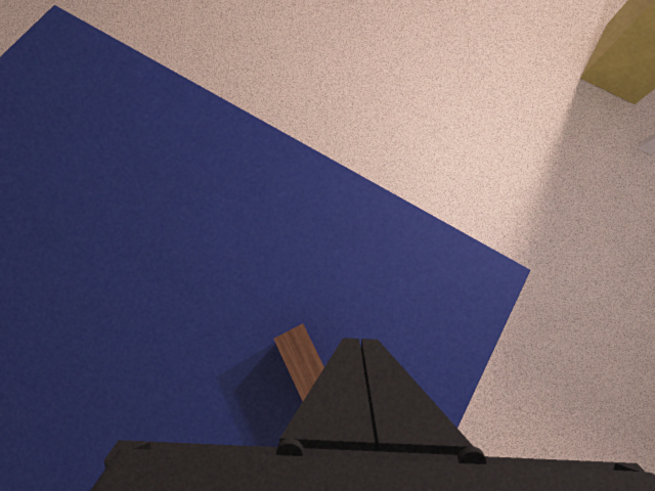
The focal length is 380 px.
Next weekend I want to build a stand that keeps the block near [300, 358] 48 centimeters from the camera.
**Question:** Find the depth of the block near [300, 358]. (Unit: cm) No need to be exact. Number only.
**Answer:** 39

